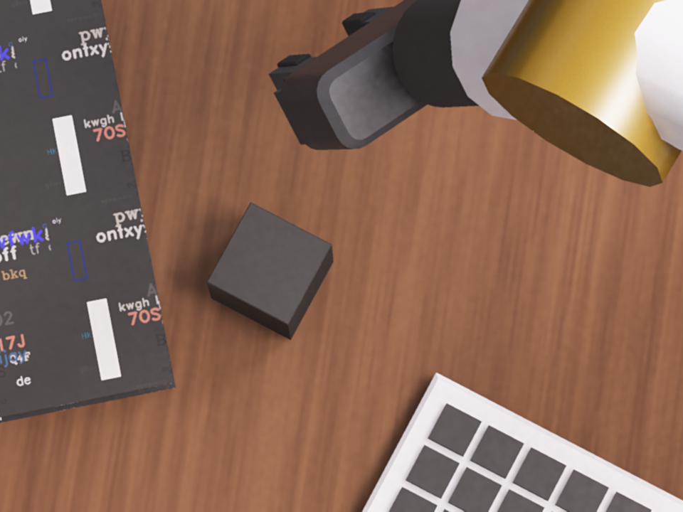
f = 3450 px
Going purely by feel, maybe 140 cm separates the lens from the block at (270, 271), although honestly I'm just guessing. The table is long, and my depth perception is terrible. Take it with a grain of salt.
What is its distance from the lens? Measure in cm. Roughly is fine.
137
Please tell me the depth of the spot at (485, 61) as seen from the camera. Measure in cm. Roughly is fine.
115
